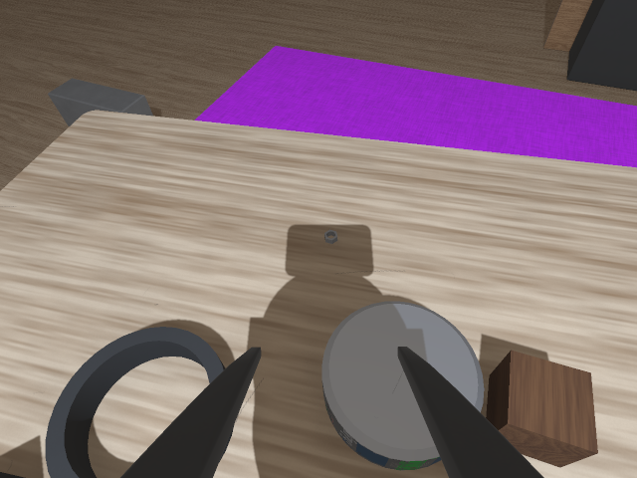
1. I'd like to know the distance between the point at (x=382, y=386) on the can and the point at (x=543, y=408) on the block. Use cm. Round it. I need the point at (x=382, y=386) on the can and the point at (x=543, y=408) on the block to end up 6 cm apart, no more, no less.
Approximately 8 cm.
